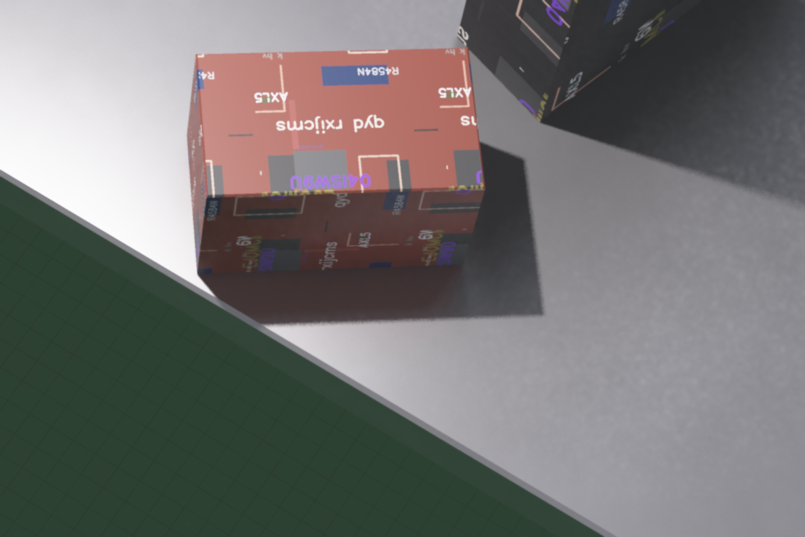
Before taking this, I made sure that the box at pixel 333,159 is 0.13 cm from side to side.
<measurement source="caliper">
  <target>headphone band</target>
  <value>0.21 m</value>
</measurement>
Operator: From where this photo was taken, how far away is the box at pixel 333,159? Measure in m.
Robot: around 1.31 m
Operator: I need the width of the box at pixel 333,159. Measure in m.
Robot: I think there's been a mix-up: it looks like 0.13 m, not 0.13 cm.
